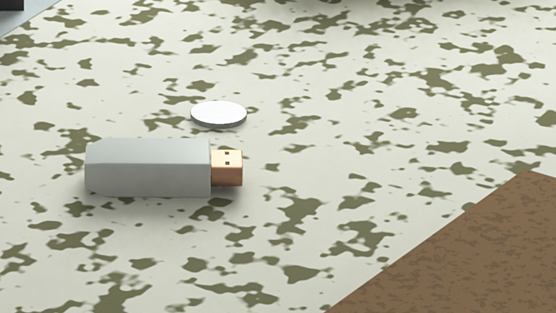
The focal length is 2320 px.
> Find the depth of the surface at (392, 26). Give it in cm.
Estimated at 84.6 cm.
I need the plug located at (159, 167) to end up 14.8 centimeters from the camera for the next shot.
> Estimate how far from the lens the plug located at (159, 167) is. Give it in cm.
The camera is 70.6 cm from the plug located at (159, 167).
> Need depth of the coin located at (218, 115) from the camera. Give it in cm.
76.4 cm, roughly.
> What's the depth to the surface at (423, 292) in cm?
It's roughly 61.4 cm from the lens.
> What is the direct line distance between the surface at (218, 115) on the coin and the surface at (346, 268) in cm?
11 cm
